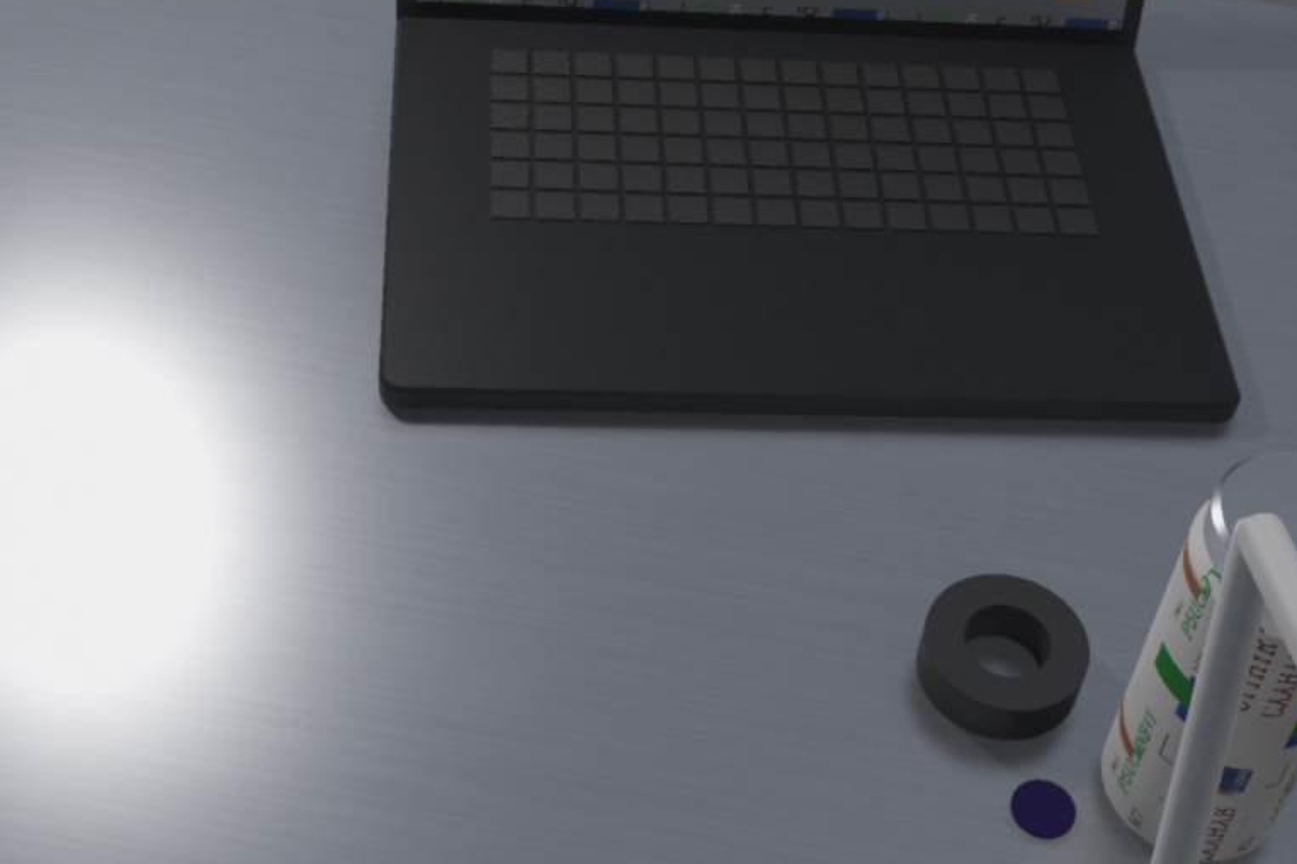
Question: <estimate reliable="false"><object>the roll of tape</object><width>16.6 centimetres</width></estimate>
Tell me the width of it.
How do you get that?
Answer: Distance ≈ 81.7 cm
Edges: (924, 631), (1082, 684)
Span in the image = √((1082 - 924)² + (684 - 631)²) = 167 px
Focal length ≈ 2280 px
Actual span = distance · span in the image / focal length = 81.7 · 167 / 2280 = 6.0 cm
